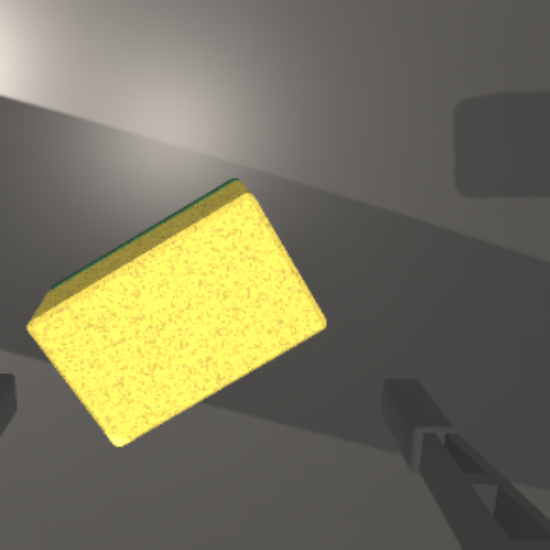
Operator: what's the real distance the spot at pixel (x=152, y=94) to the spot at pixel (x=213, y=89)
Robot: Approx. 2.3 cm.
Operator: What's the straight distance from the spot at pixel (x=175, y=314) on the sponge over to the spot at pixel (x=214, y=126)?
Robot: Approx. 7.3 cm.
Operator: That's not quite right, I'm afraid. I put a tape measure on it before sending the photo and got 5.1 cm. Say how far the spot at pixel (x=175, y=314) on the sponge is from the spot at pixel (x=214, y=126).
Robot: 5.1 cm.
